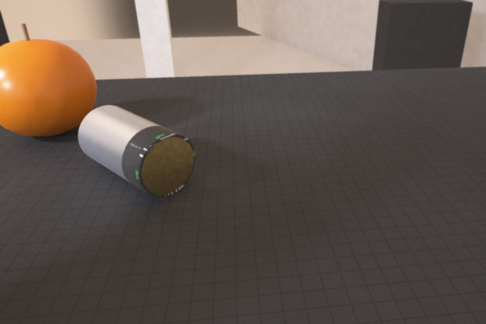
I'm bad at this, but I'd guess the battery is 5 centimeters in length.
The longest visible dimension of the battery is 6.8 centimeters.
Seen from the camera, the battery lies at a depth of 18.9 centimeters.
